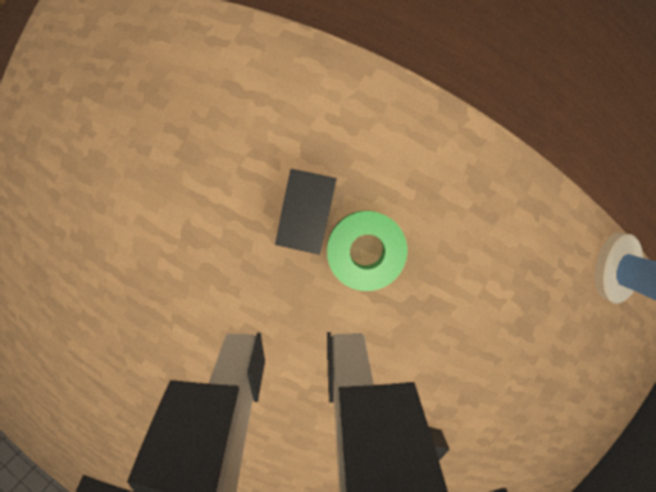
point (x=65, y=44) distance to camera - 26.2 centimeters
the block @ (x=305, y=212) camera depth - 25.7 centimeters
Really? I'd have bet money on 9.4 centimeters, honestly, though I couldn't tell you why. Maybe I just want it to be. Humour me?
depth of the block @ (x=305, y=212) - 25.7 centimeters
